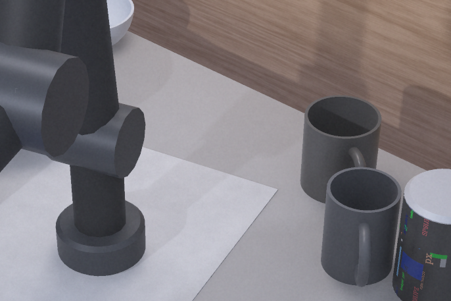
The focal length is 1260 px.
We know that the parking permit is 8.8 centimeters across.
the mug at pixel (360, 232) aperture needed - 6.3 centimeters
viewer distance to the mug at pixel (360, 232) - 107.5 centimeters
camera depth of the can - 104.4 centimeters
